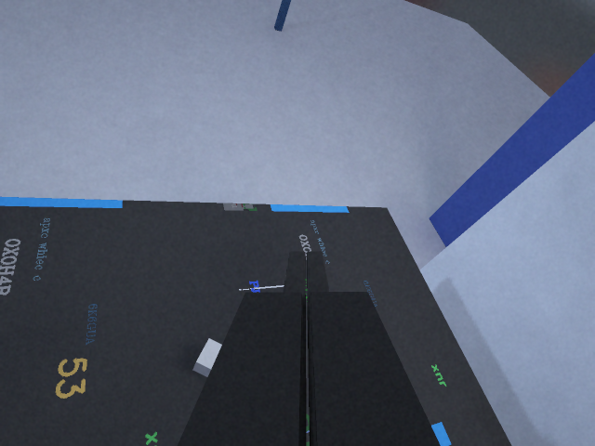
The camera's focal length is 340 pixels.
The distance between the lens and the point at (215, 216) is 14.4 inches.
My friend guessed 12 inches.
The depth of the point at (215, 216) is 14.4 inches.
